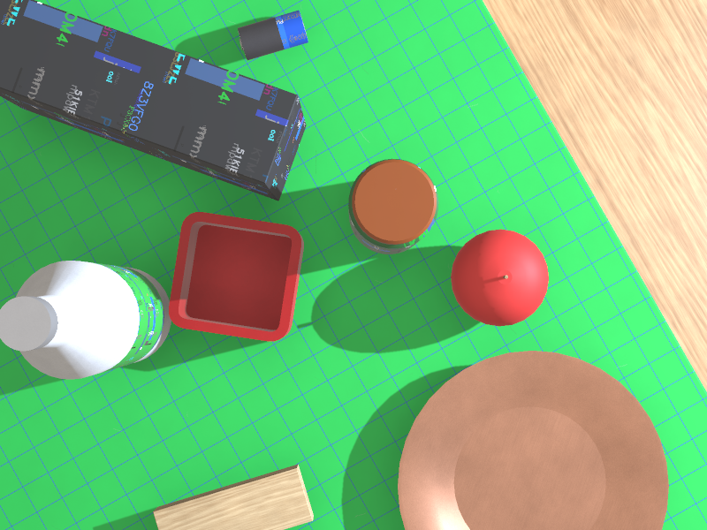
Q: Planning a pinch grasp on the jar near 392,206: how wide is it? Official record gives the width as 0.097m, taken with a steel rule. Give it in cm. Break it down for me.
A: Actual size = 9.7 cm (as stated)
There's nothing to calculate: the width is 9.7 cm.
